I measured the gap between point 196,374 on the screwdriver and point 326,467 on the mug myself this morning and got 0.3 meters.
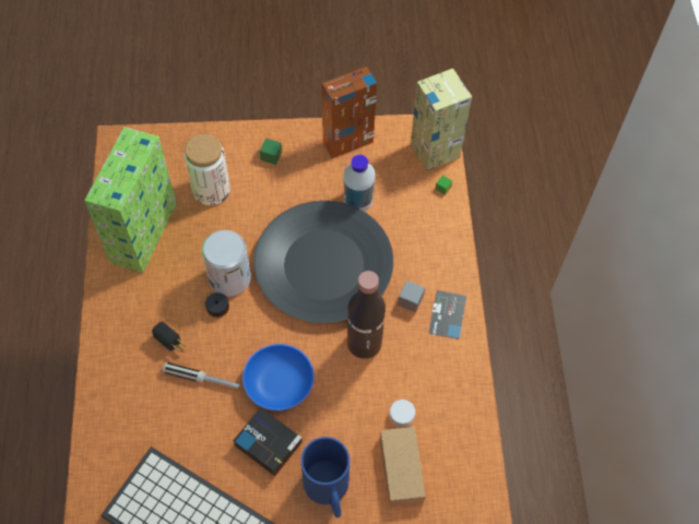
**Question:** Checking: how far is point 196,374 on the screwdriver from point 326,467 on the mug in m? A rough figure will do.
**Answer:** 0.3 meters

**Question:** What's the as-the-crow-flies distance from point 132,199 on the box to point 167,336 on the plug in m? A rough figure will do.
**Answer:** 0.3 meters

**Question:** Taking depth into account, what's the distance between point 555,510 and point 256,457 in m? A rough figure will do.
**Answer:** 1.2 meters

